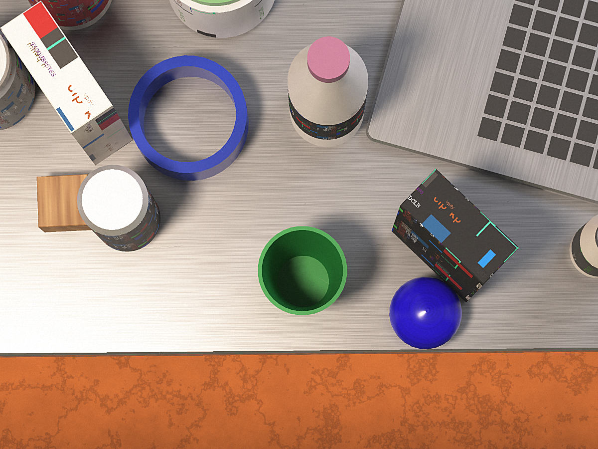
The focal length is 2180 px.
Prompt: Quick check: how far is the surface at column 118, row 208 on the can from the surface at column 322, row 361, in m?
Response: Approx. 1 m.

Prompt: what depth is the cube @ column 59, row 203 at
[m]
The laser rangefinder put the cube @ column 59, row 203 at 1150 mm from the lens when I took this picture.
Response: 1.15 m.

